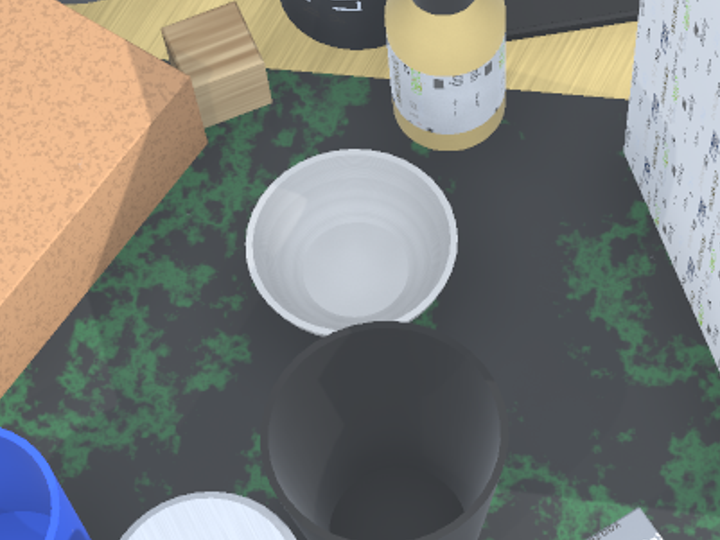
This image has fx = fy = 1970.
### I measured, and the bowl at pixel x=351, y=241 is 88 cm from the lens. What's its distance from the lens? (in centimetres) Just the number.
88

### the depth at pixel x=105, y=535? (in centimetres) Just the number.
83

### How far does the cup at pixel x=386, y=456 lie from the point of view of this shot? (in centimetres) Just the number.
82

